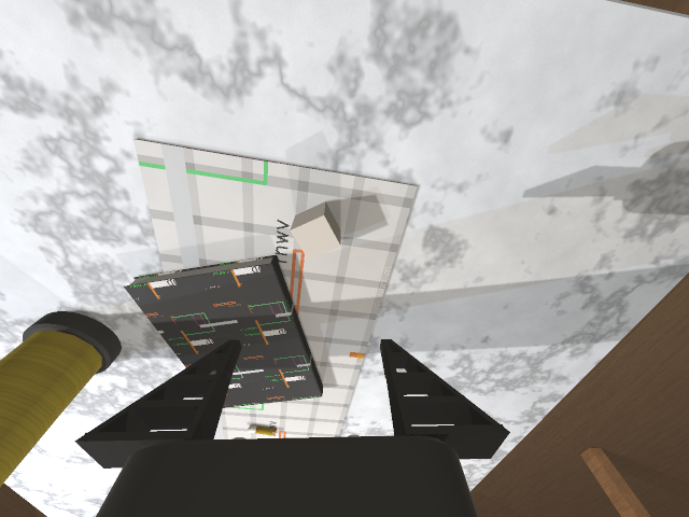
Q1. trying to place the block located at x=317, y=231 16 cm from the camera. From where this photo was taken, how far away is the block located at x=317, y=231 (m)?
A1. 0.222

